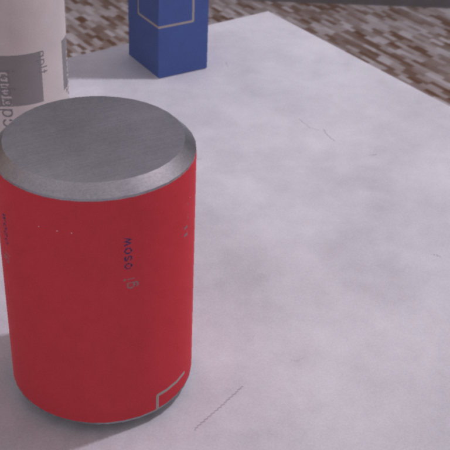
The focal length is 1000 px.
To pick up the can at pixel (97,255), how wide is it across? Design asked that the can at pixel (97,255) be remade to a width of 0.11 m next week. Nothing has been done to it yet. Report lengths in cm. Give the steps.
Depth ≈ 37.2 cm
Opposite edges: (3, 269), (193, 250)
Apparent size = √((193 − 3)² + (269 − 250)²) = 191 px
Real size = depth × apparent size / focal length = 37.2 × 191 / 1000 = 7.1 cm
